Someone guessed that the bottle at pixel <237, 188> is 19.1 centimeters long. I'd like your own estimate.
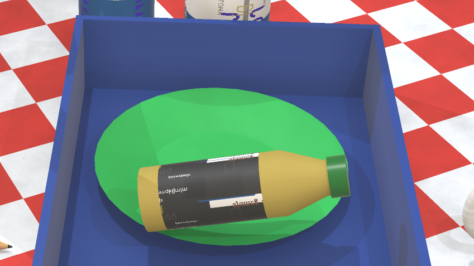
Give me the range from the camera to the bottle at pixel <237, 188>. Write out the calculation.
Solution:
Physical size: about 14.9 cm
Opposite edges: (138, 200), (348, 175)
Size in pixels = sqrt((348 - 138)^2 + (200 - 175)^2) = 211 px
Focal length: about 1190 px
Depth = focal length * physical size / size in pixels = 1190 * 14.9 / 211 = 84.0 cm
